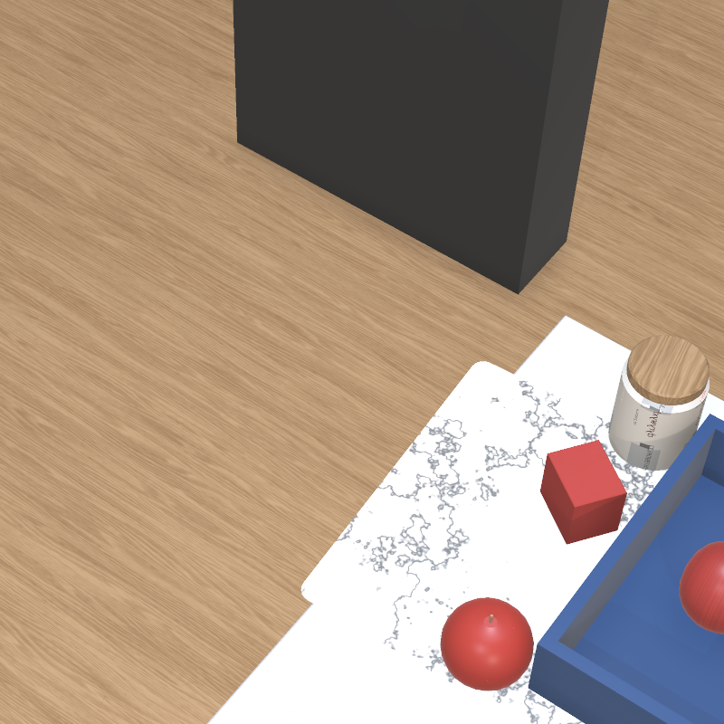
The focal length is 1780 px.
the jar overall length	0.13m
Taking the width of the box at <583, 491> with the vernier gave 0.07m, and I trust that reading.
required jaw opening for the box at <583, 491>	0.07m
